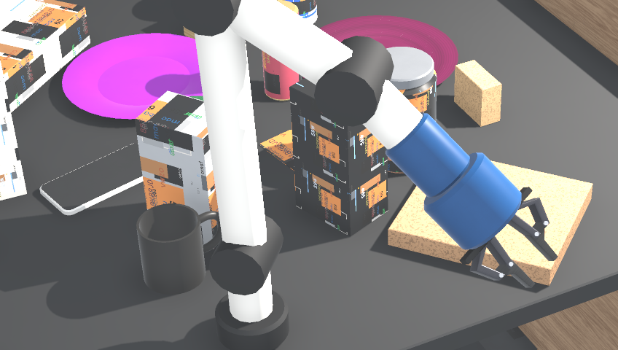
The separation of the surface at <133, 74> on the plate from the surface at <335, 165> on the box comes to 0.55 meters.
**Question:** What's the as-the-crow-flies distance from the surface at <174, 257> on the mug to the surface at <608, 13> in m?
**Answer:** 0.87 meters

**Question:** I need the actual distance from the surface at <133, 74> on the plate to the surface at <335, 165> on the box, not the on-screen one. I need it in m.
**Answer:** 0.55 meters

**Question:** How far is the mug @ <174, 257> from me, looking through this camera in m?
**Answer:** 1.79 meters

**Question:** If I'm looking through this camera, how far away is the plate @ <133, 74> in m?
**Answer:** 2.27 meters

